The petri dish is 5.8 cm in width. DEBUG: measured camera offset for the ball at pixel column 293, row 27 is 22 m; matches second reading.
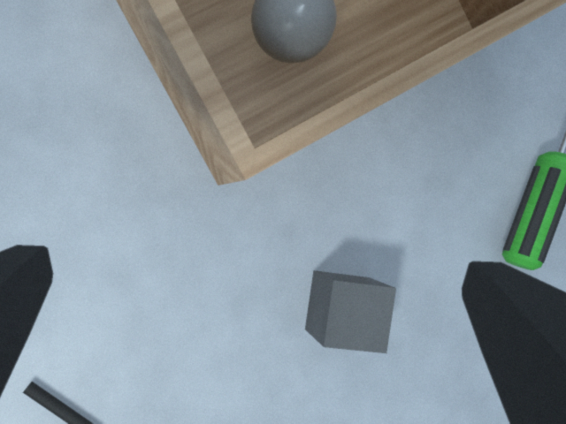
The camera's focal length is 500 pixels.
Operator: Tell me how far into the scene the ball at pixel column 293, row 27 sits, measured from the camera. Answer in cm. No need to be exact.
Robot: Roughly 22 cm. The 22 m figure must have the wrong number or unit.
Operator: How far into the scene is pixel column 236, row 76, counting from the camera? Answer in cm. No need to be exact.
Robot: It's roughly 25 cm from the lens.
